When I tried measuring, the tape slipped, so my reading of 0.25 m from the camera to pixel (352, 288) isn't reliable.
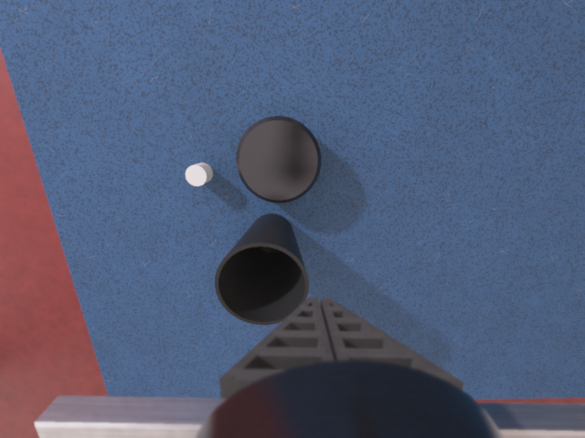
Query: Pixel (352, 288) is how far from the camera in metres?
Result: 0.337 m
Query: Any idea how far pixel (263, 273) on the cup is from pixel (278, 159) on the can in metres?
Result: 0.12 m
